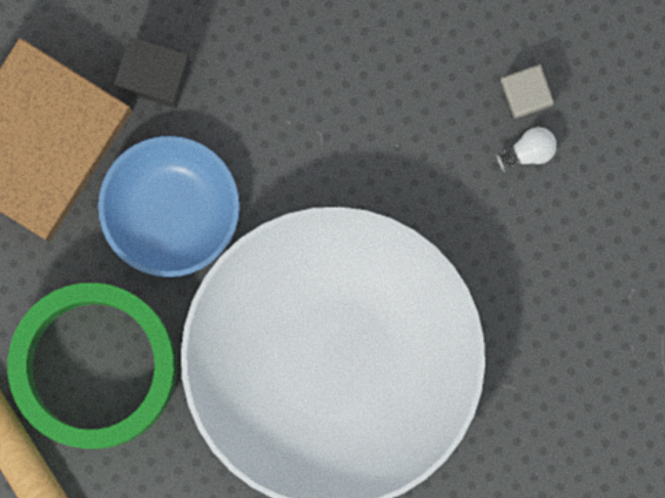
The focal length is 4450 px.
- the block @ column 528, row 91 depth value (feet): 8.7
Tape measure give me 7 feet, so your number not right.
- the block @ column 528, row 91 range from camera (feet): 7
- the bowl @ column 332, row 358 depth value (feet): 7
